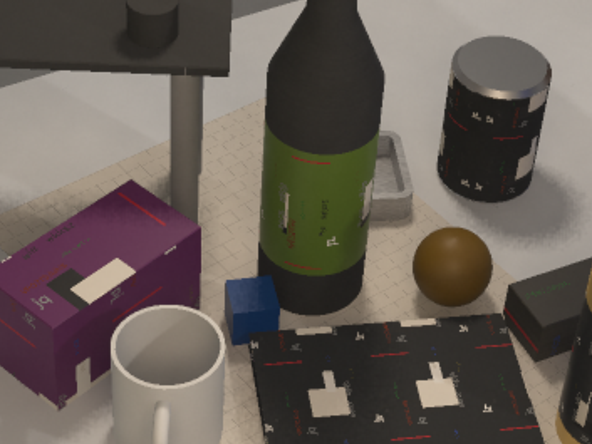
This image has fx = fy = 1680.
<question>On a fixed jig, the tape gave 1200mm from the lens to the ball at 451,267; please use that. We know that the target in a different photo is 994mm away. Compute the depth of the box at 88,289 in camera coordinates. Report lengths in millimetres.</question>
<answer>1120mm from the camera.</answer>
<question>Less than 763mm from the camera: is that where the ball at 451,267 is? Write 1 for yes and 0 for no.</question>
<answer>0</answer>
